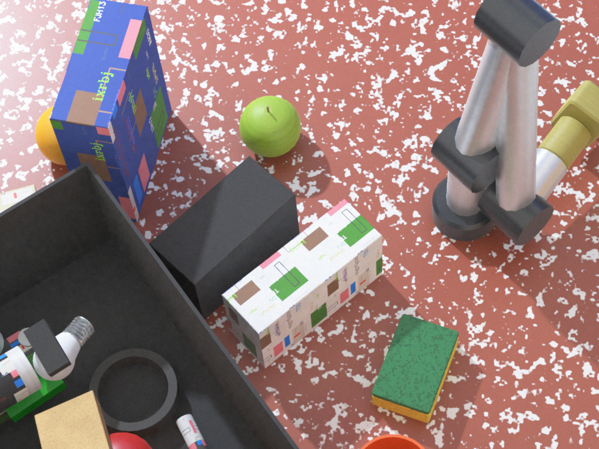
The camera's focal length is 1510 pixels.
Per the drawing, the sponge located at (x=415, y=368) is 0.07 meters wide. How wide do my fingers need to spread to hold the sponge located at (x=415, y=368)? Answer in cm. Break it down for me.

Actual size ≈ 7.0 cm (from the question)
No estimate is needed, so the answer is 7.0 cm.
